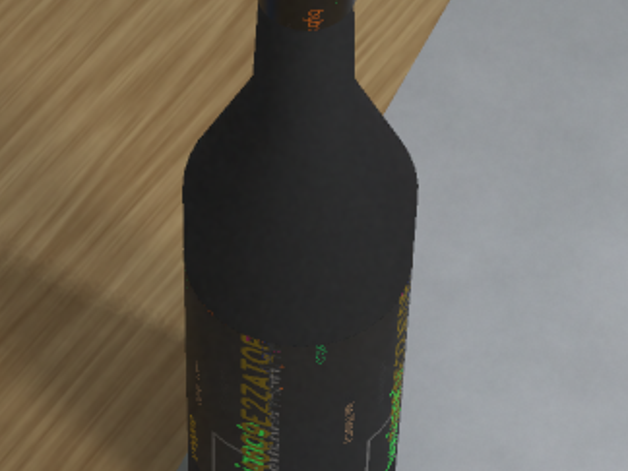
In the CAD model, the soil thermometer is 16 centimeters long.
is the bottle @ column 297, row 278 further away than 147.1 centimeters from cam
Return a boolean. false
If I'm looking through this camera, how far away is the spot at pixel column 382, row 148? 100.3 centimeters
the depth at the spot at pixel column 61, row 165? 126.3 centimeters
